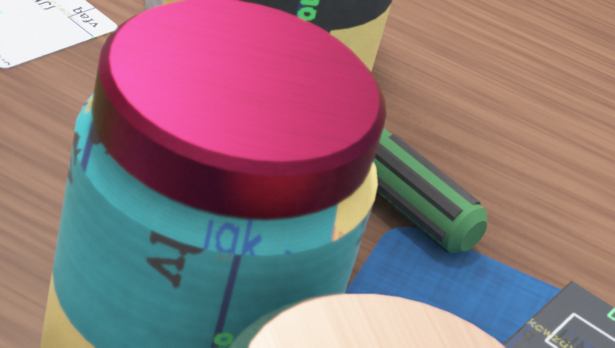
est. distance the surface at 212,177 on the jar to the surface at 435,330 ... 5.1 cm.
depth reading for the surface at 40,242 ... 47 cm.
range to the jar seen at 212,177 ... 29.4 cm.
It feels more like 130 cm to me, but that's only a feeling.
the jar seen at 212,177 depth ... 29.4 cm.
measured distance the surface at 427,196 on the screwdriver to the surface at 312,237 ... 19.6 cm.
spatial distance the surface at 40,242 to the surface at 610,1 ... 30.4 cm.
